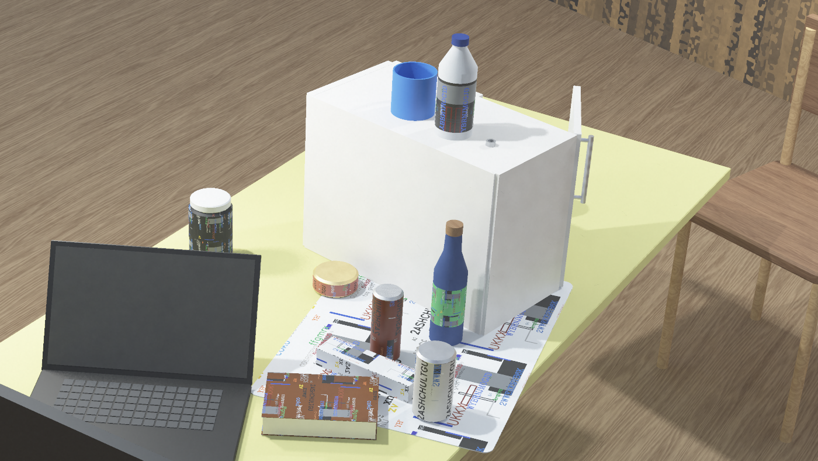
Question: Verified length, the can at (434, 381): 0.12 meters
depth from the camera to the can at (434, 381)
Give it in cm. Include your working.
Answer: Real size: about 12.0 cm (given)
Edges: (430, 422), (437, 340)
Size in pixels = sqrt((437 - 430)^2 + (422 - 340)^2) = 82 px
Focal length: about 1540 px
Depth = focal length * real size / size in pixels = 1540 * 12.0 / 82 = 225.4 cm
